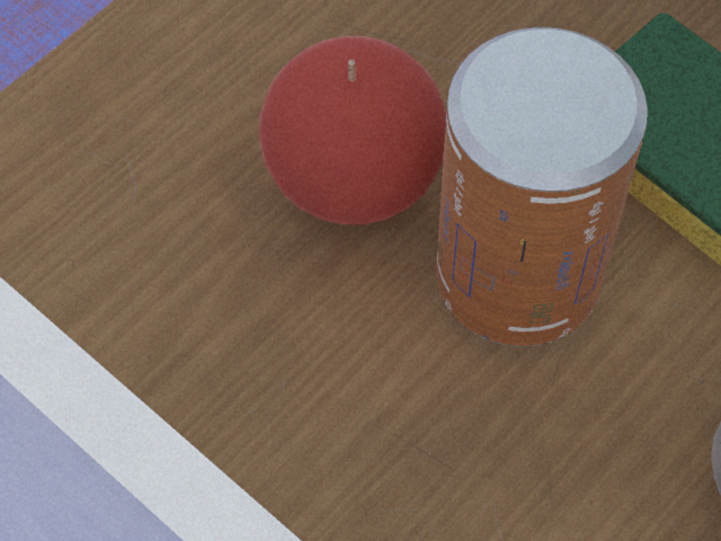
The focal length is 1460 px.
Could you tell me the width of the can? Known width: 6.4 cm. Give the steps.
Actual size = 6.4 cm (given)
Answer: 6.4 cm
